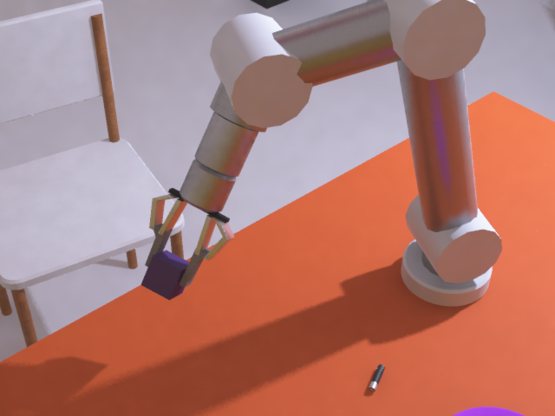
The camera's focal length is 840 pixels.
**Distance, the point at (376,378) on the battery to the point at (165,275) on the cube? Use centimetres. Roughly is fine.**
32 centimetres

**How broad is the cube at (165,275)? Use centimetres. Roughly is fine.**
5 centimetres

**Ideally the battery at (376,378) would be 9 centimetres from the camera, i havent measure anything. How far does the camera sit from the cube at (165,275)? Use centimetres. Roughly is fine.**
113 centimetres

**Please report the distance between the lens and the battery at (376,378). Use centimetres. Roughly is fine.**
116 centimetres

